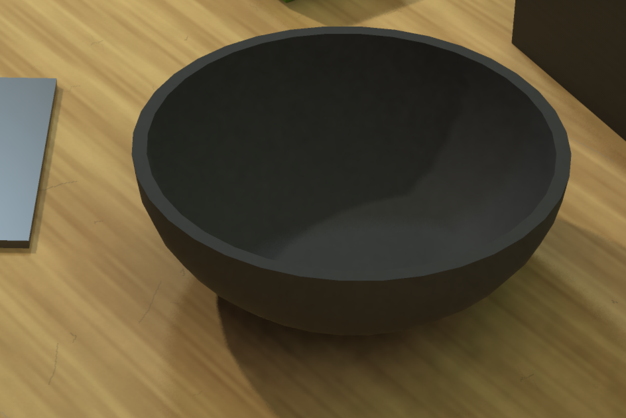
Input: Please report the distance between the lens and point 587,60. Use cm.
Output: Approximately 49.7 cm.
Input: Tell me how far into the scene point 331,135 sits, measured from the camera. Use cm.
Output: Approximately 47.4 cm.
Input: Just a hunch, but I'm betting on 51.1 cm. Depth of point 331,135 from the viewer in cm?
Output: Approximately 47.4 cm.
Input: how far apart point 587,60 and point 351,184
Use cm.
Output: Approximately 6.7 cm.
